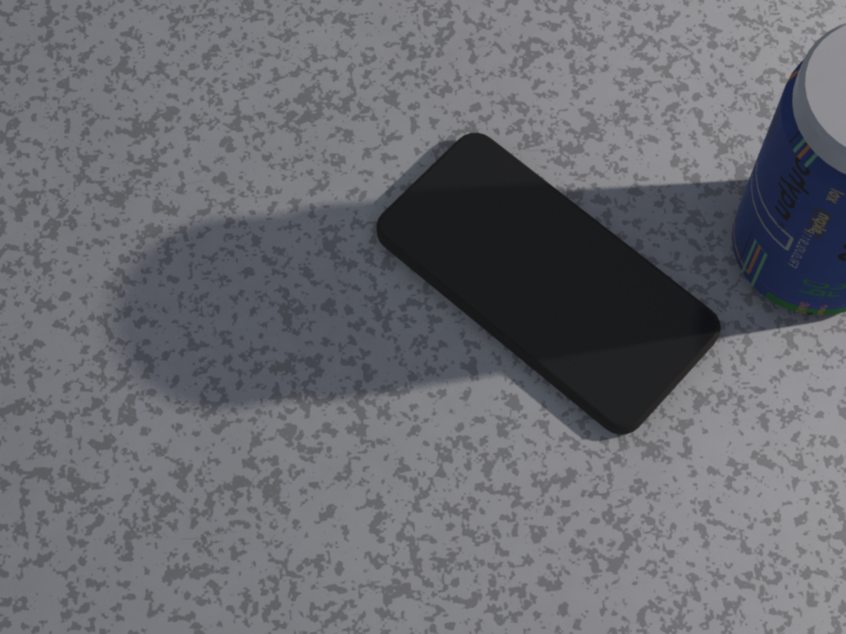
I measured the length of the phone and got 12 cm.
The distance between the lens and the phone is 58 cm.
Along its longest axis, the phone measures 12 cm.
